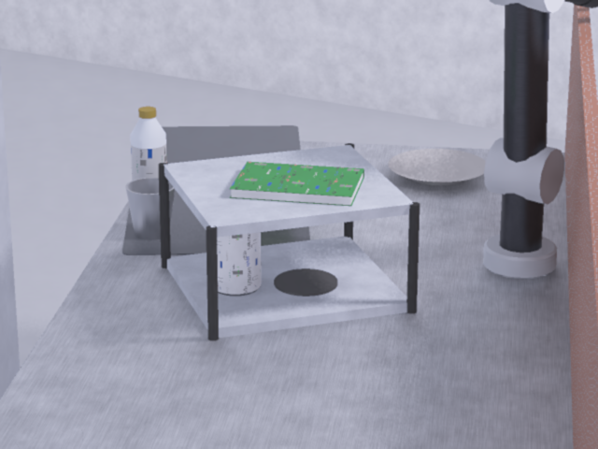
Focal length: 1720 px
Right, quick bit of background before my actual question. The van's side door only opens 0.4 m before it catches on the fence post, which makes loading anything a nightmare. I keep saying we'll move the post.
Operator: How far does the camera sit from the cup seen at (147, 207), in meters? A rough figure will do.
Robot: 2.7
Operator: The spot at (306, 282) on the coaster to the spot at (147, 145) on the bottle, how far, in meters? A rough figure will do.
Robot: 0.5
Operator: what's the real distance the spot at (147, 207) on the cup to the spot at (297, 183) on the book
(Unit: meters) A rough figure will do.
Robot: 0.3
